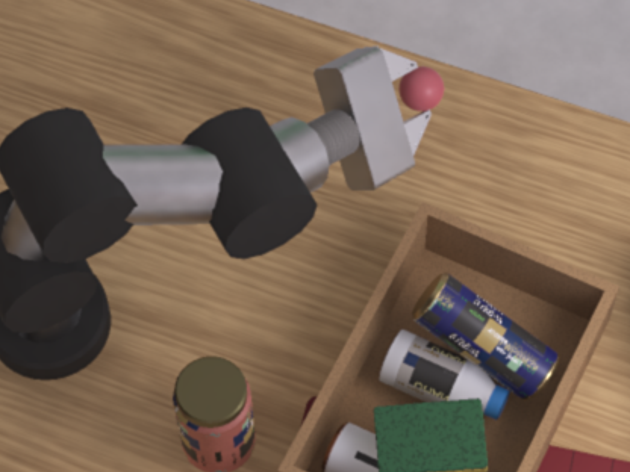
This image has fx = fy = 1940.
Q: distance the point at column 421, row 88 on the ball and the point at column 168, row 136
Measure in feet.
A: 1 ft
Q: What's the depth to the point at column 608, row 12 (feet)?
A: 9 ft
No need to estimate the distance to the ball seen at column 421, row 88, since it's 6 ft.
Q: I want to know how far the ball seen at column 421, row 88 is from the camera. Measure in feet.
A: 6 ft
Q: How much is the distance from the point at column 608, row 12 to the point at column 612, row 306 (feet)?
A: 4 ft
